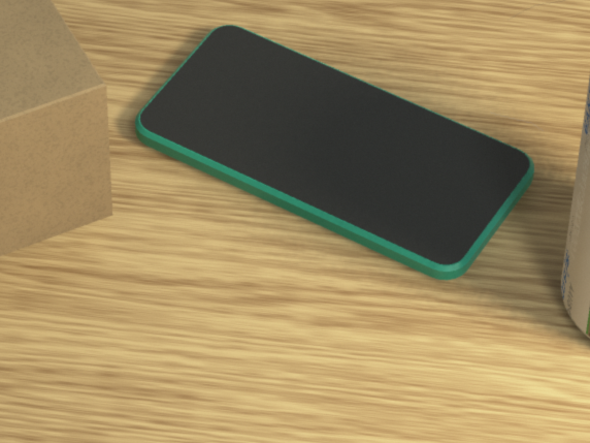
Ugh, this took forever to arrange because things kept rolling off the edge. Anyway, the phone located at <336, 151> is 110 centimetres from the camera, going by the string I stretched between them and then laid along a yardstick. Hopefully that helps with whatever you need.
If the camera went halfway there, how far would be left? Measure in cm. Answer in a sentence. It works out to 55 centimetres.
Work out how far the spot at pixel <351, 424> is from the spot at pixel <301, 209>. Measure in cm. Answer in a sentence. Measured in 3D, the distance from the spot at pixel <351, 424> to the spot at pixel <301, 209> is 10.1 centimetres.
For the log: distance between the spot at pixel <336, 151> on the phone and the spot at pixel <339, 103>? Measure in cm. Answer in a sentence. The direct distance between the spot at pixel <336, 151> on the phone and the spot at pixel <339, 103> works out to 2.6 centimetres.
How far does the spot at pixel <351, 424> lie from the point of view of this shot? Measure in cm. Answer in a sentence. Measured from the camera, the spot at pixel <351, 424> is 102.2 centimetres away.
